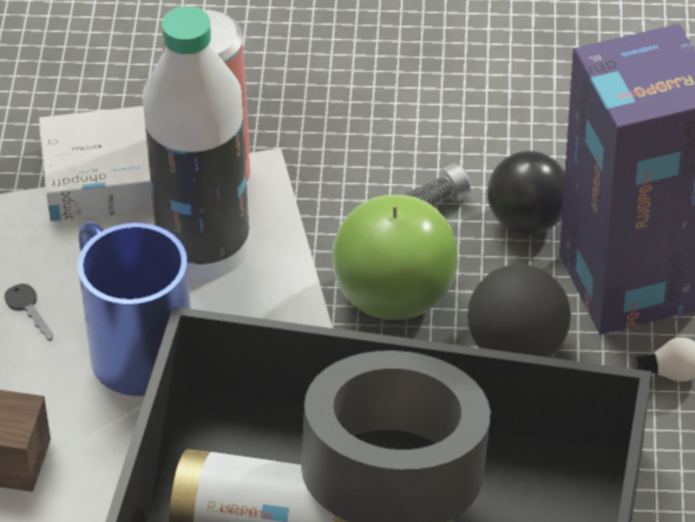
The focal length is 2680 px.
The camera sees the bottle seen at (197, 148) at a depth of 5.6 feet.
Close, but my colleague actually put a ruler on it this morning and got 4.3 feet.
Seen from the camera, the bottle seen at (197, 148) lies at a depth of 4.3 feet.
